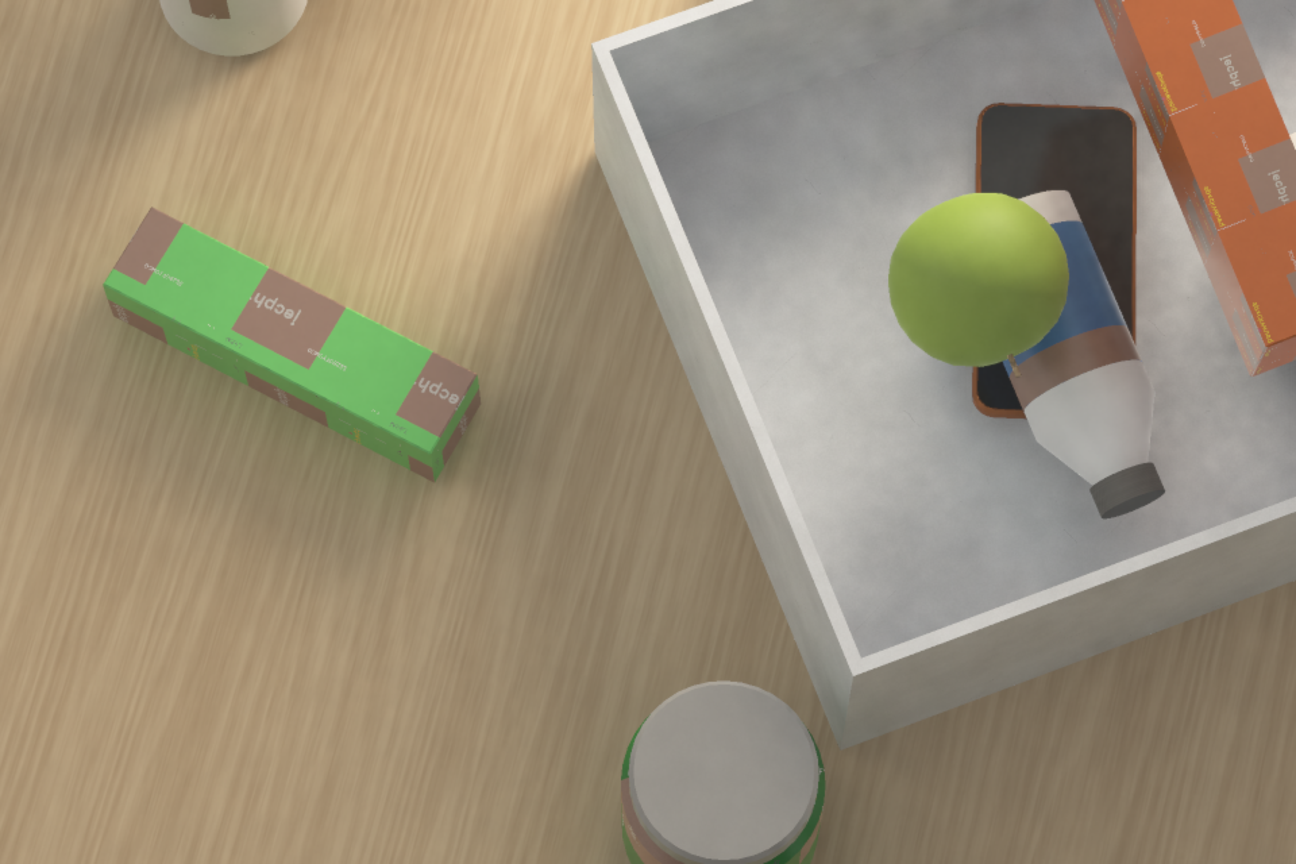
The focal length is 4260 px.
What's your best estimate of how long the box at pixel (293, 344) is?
17 cm

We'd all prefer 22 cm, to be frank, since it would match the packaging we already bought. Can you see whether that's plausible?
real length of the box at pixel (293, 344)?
17 cm

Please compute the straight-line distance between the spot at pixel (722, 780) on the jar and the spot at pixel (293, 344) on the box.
28 cm

